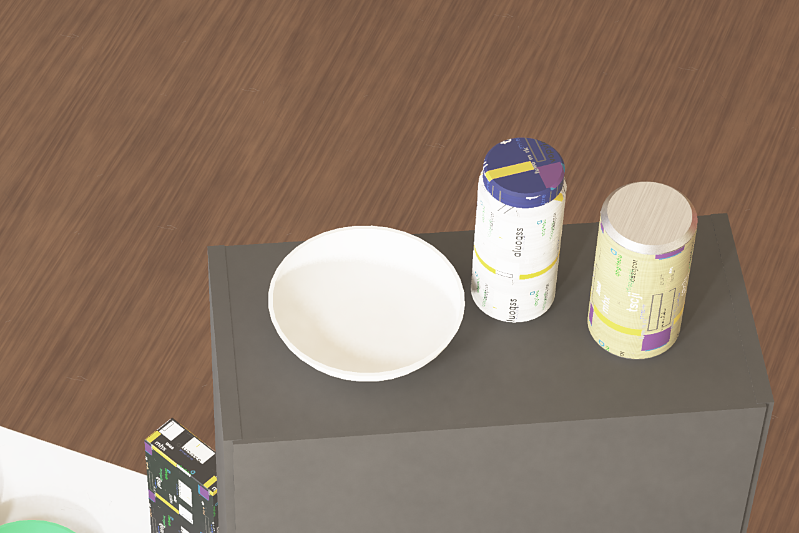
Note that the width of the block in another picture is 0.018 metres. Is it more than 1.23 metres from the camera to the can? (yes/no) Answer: Yes.
